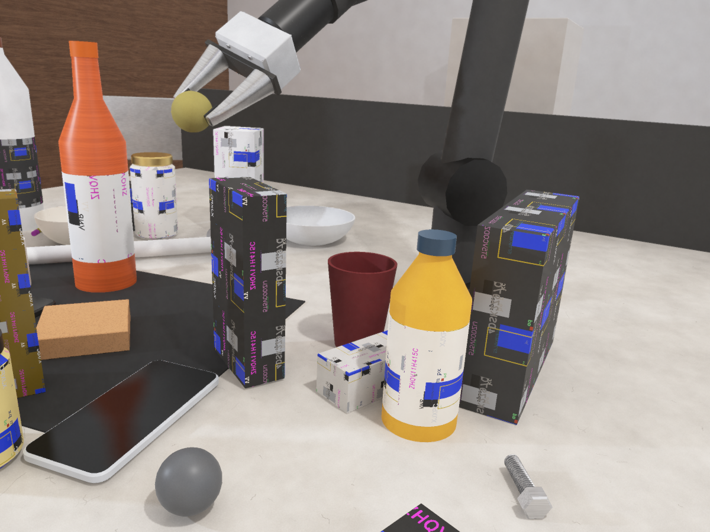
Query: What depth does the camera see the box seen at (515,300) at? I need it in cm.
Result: 46 cm.
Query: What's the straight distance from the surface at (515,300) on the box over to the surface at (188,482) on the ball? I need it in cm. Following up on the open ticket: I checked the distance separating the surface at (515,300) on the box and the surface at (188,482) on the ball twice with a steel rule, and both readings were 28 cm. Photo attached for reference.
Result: 28 cm.
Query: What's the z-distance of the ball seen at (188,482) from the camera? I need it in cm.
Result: 35 cm.
